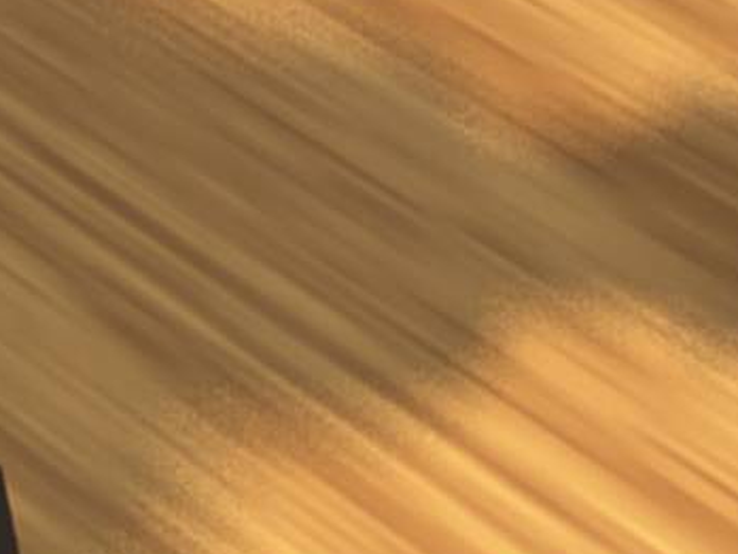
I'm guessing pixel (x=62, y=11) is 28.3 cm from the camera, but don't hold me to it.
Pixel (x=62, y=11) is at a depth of 21.6 cm.
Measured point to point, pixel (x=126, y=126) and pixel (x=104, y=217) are 1.7 cm apart.
